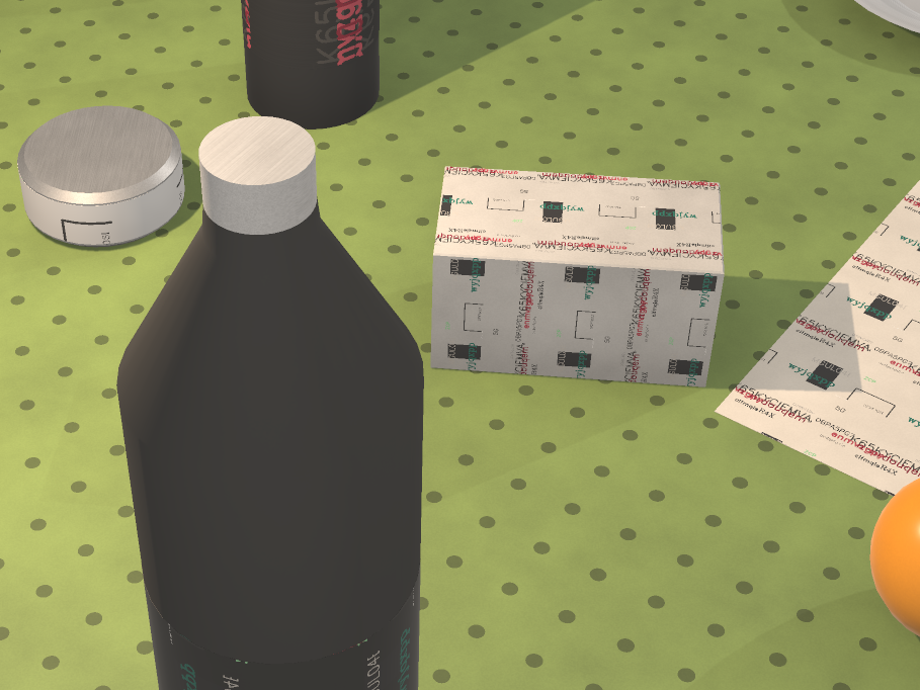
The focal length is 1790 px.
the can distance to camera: 91.4 cm.
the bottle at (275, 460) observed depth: 48 cm.
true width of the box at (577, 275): 12.9 cm.
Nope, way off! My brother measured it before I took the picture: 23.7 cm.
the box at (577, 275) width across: 23.7 cm.
